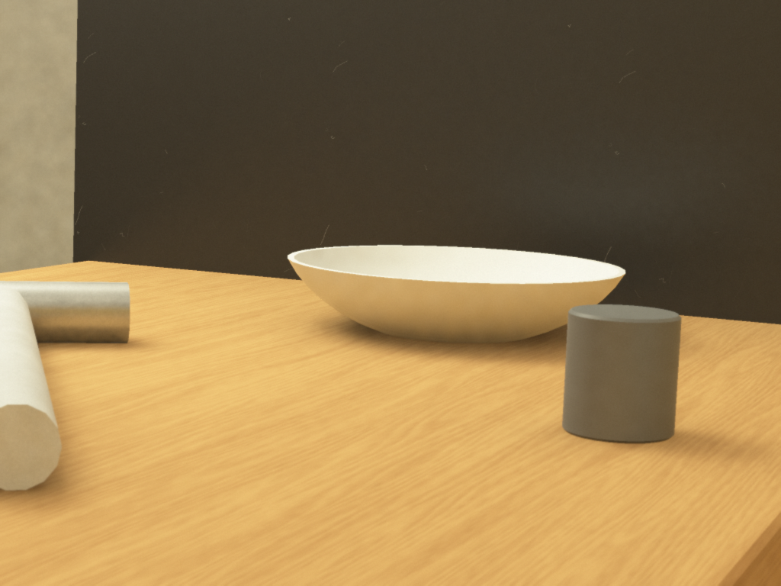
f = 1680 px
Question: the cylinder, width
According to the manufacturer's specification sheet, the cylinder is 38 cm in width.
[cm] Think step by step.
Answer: 38 cm can't be right, so I'll go by the picture.
Depth ≈ 57.9 cm
Edges: (565, 371), (677, 377)
Span in pixels = √((677 - 565)² + (377 - 371)²) = 112 px
Actual span = depth · span in pixels / focal length = 57.9 · 112 / 1680 = 3.9 cm
